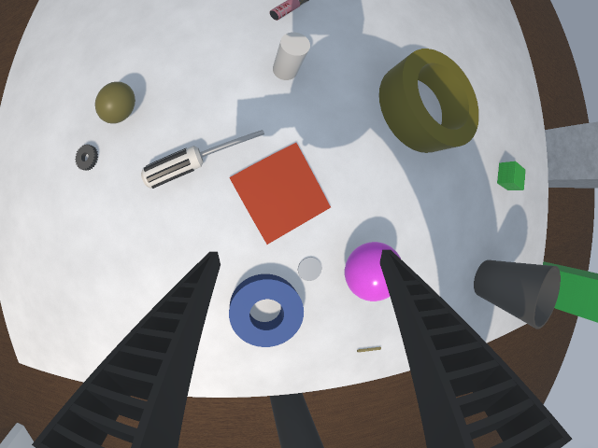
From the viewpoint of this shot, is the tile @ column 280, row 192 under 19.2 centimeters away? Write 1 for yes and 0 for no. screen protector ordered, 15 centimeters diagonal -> 0
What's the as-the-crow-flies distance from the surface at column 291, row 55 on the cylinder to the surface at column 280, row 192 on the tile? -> 12.3 centimeters
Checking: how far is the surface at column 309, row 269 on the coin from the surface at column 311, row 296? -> 2.9 centimeters
